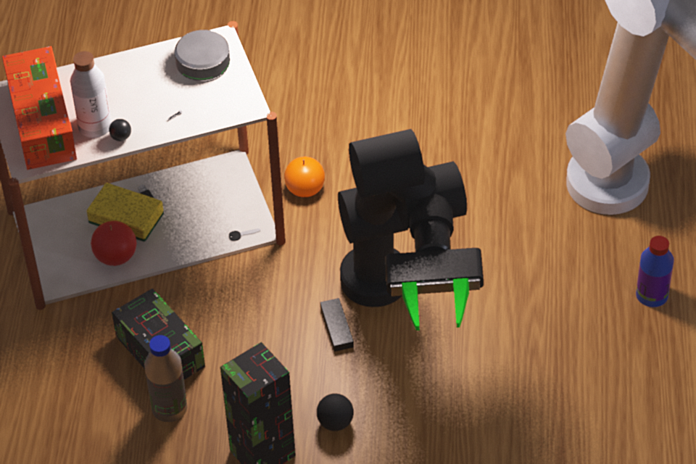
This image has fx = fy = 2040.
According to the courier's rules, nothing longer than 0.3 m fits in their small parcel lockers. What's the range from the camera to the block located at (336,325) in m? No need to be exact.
Around 3.2 m.

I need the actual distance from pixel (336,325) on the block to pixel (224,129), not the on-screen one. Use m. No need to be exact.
Around 0.4 m.

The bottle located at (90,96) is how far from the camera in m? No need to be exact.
Around 3 m.

